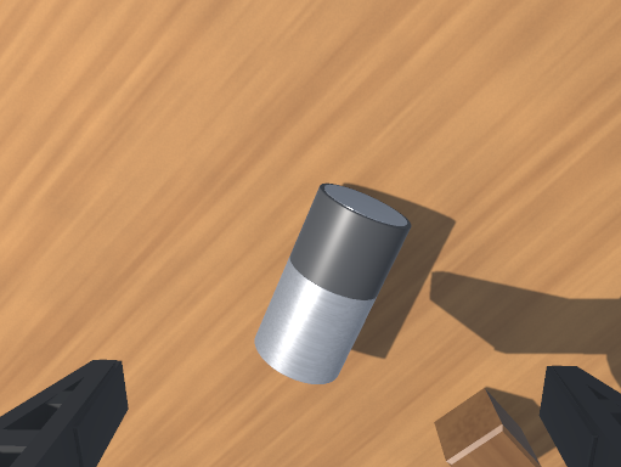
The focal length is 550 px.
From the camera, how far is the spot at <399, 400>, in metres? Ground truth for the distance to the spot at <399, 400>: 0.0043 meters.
It looks closer to 0.223 meters, so I'd double-check that 0.0043 meters.
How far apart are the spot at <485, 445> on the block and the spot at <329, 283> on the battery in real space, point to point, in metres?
approximately 0.088 meters
